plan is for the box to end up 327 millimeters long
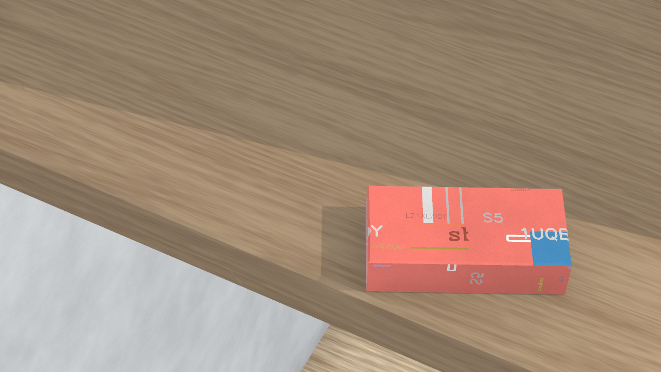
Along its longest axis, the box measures 81 millimeters.
